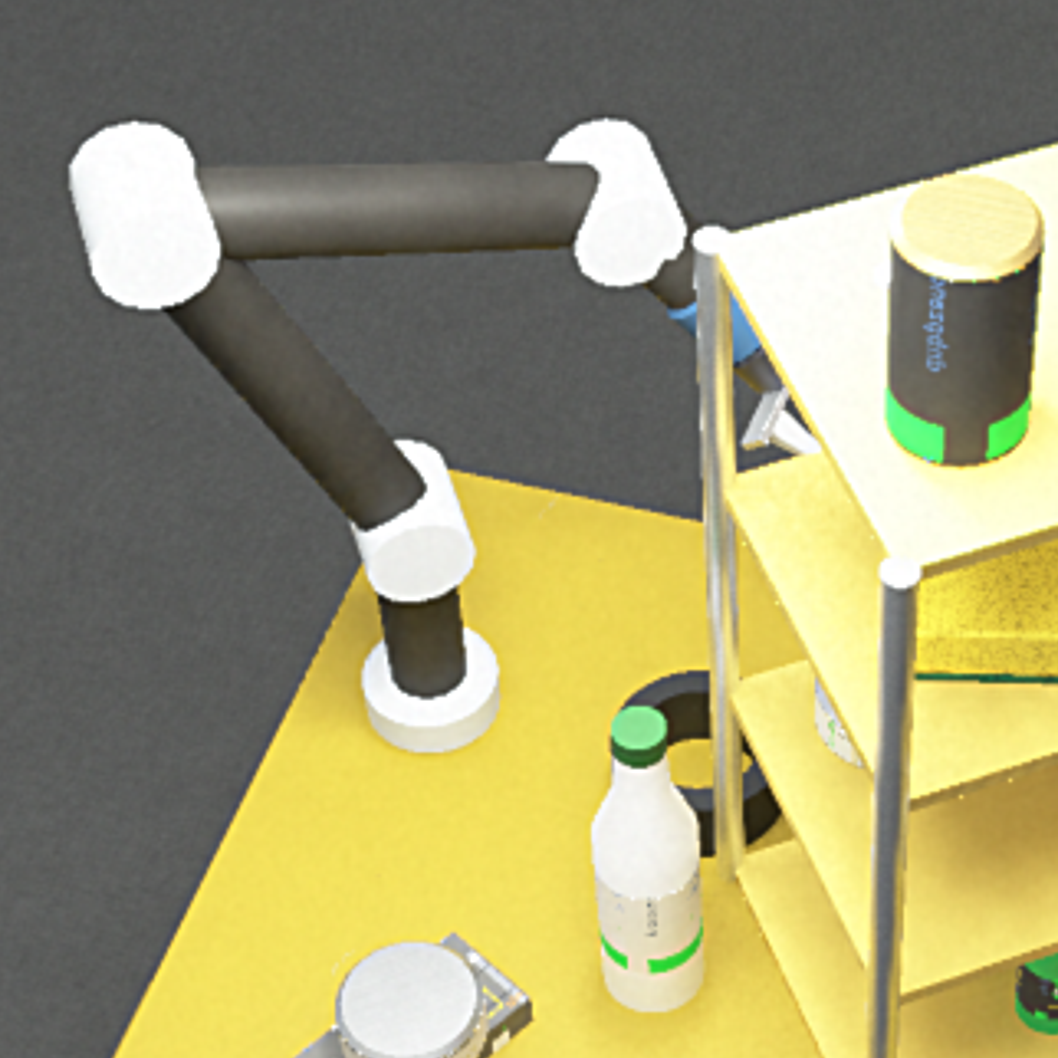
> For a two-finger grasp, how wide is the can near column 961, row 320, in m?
0.06 metres
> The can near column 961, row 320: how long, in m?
0.13 metres
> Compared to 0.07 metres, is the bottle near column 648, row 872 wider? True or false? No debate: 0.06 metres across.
false
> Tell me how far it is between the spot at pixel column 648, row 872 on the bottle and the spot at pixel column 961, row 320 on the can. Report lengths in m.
0.52 metres
